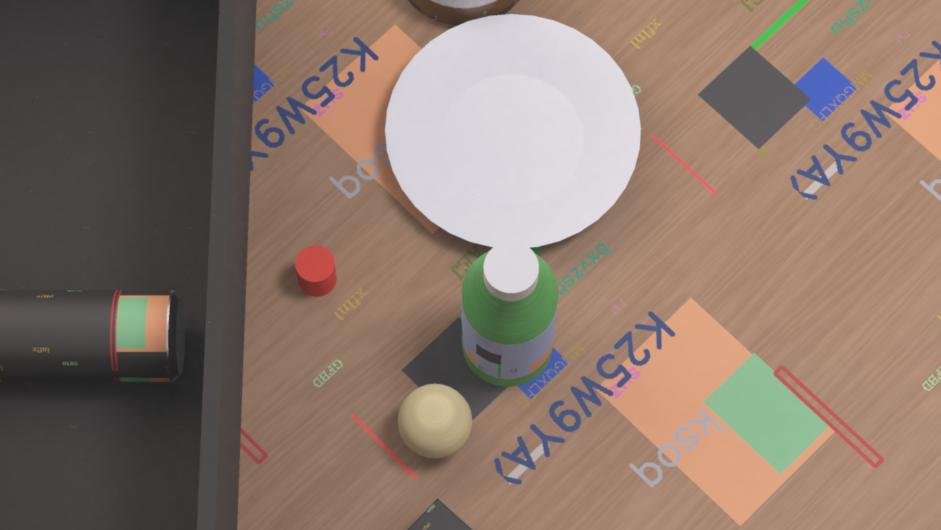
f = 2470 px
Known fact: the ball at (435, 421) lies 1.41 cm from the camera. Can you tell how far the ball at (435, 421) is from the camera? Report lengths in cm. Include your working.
1.41 cm can't be right, so I'll go by the picture.
Actual size ≈ 4.2 cm
Opposite edges: (398, 421), (471, 421)
Size in pixels = 471 - 398 = 73 px
Distance from the camera = focal length * actual size / size in pixels = 2470 * 4.2 / 73 = 142.1 cm
